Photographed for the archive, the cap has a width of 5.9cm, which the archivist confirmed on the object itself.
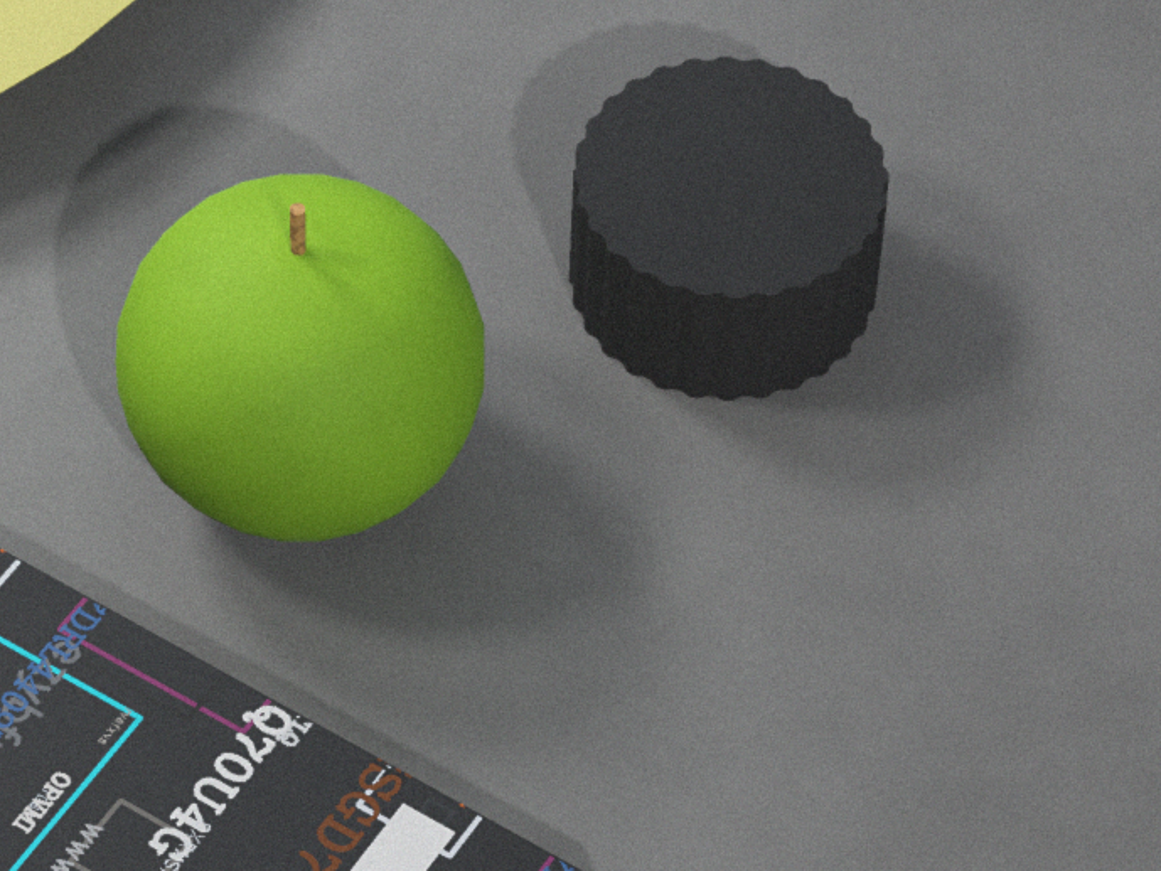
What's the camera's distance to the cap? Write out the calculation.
Physical size: about 5.9 cm (as stated)
Edge pixels: (571, 216), (882, 240)
Size in pixels = sqrt((882 - 571)^2 + (240 - 216)^2) = 312 px
Focal length: about 4980 px
Distance from the camera = focal length * physical size / size in pixels = 4980 * 5.9 / 312 = 94.2 cm
